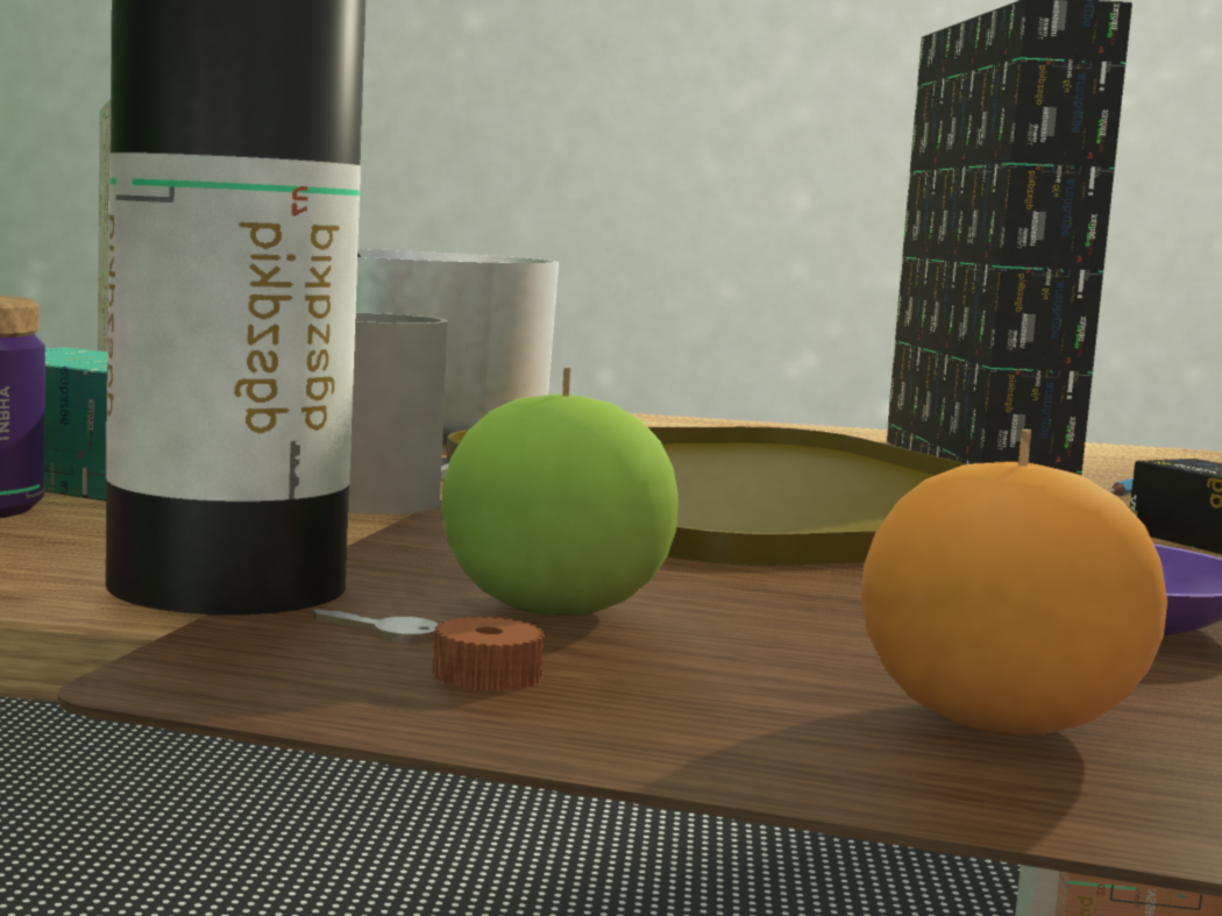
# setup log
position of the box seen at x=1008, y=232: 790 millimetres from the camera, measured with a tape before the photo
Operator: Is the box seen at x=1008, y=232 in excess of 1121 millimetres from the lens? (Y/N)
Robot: N
